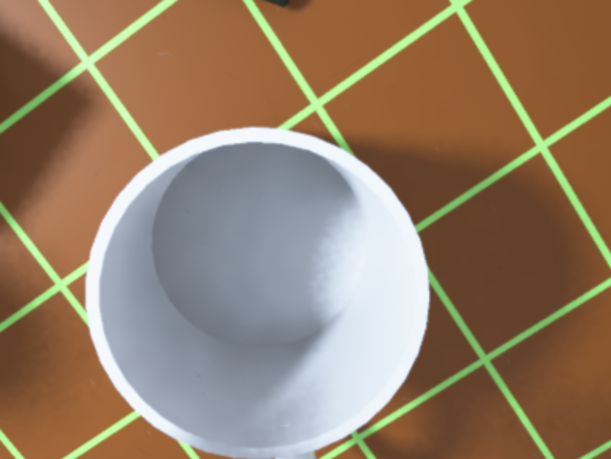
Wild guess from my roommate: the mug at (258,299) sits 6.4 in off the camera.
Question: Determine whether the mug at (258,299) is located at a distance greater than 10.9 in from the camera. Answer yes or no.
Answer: No

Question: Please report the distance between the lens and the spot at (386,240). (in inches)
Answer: 6.9

